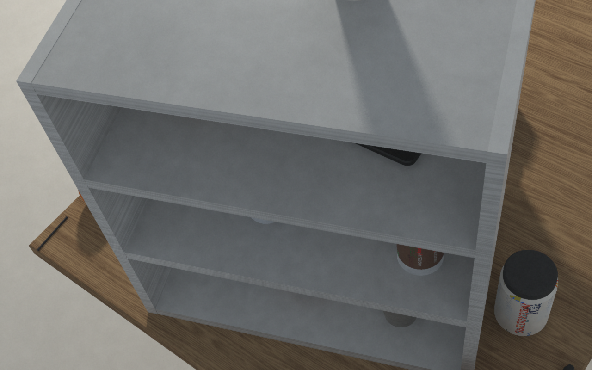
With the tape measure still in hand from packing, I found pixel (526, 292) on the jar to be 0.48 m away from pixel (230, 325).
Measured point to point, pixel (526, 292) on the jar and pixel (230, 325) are 0.48 m apart.
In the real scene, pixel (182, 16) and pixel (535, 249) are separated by 0.758 m, point to point.
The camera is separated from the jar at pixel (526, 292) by 1.208 m.
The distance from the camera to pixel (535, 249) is 1.404 m.
